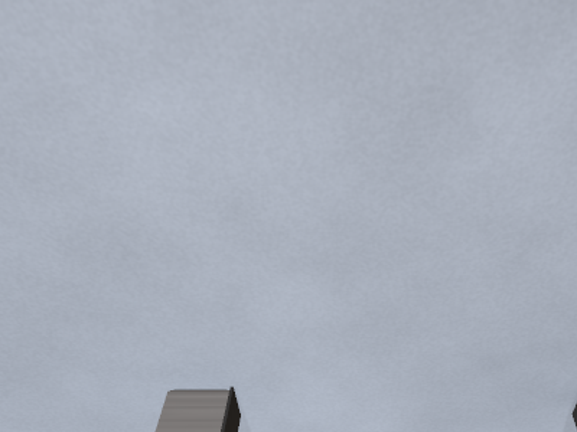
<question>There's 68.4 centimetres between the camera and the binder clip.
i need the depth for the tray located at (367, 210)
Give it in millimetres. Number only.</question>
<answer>88</answer>
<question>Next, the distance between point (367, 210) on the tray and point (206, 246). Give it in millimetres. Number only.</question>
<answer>28</answer>
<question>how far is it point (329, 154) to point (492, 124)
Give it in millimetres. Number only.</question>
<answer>24</answer>
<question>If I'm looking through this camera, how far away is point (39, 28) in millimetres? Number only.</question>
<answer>74</answer>
